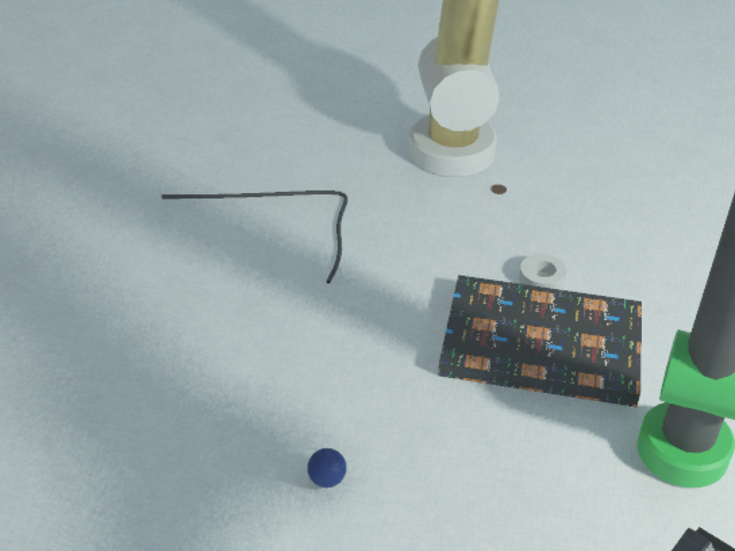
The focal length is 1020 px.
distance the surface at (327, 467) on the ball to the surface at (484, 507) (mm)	162
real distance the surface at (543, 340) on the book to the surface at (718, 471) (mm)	242
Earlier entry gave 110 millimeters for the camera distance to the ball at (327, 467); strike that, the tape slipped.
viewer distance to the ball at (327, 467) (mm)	1012
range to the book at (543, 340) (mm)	1168
